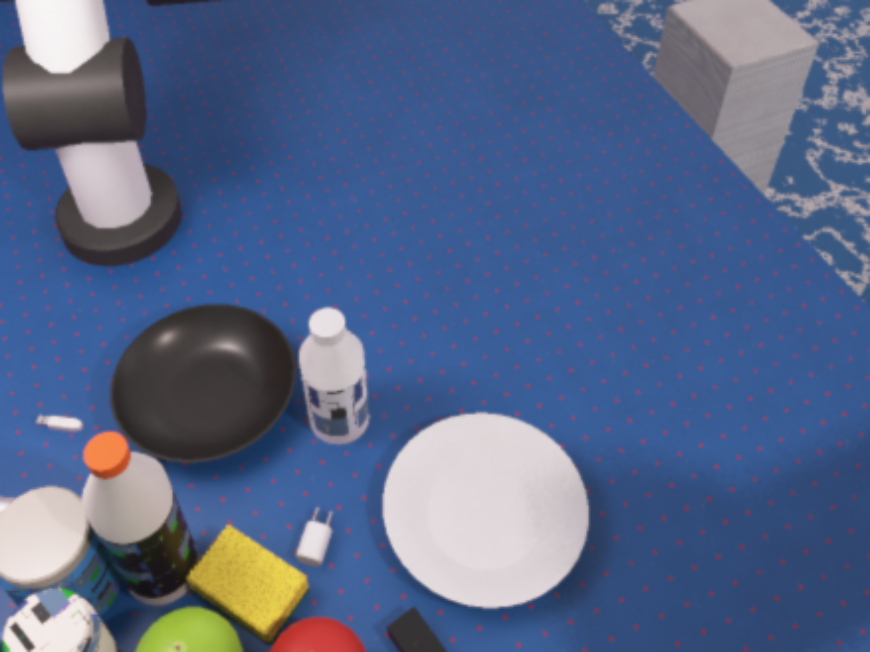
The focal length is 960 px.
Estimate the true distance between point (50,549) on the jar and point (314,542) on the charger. about 8.4 inches
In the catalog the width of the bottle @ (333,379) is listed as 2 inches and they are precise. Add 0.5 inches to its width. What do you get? 2.5 inches
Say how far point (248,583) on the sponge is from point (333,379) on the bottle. about 6.9 inches
